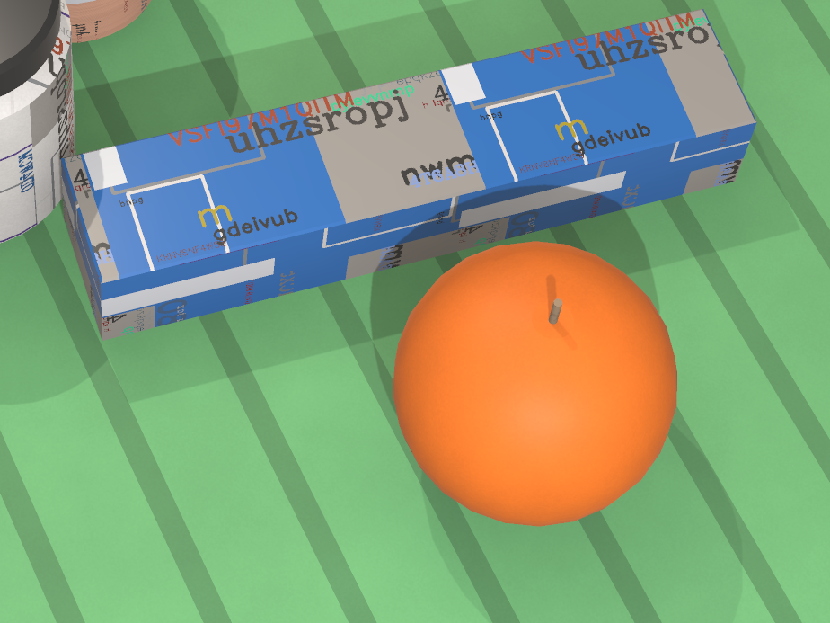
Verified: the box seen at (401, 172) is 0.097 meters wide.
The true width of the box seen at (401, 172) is 0.097 meters.
